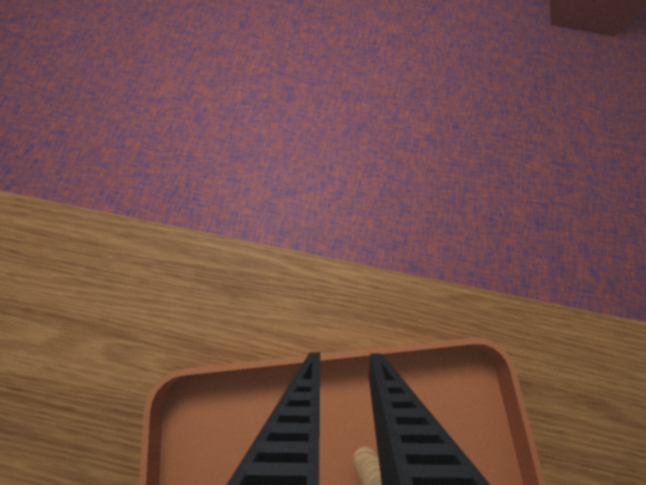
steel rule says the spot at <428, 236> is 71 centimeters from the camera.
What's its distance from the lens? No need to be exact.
71 centimeters
